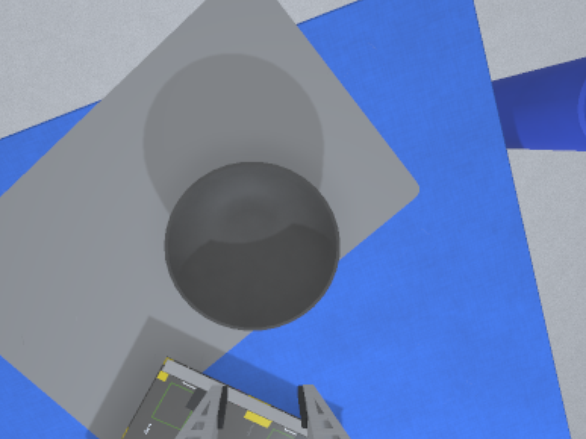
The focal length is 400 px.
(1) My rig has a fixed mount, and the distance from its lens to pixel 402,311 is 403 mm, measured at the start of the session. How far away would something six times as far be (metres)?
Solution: 2.418 meters
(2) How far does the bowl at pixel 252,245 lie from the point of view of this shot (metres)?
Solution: 0.372 meters
